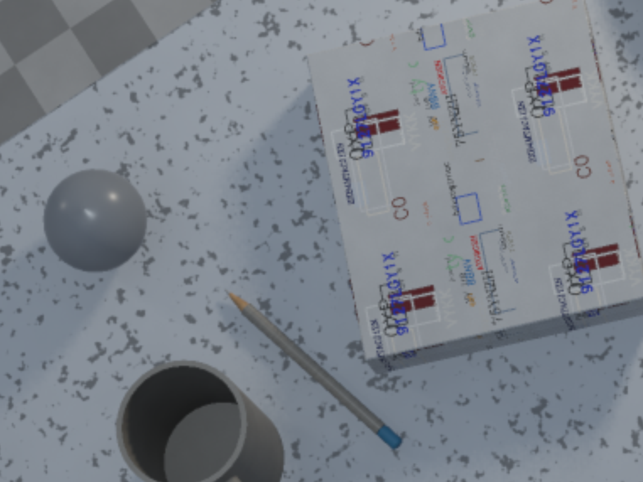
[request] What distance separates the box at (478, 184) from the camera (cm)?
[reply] around 176 centimetres
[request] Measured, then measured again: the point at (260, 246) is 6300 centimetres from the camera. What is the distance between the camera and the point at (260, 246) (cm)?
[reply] It looks closer to 181 centimetres, so I'd double-check that 6300 centimetres.
